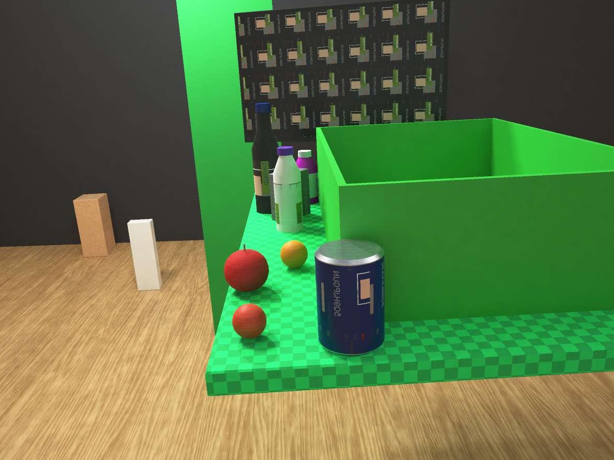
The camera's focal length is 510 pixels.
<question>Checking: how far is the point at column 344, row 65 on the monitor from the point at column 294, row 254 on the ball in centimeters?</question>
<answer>about 62.2 cm</answer>
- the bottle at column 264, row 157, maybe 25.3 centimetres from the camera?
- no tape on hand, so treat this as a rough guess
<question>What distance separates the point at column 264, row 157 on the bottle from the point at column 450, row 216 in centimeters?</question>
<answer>about 56.7 cm</answer>
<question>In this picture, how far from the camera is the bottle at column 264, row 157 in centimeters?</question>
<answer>about 106.2 cm</answer>
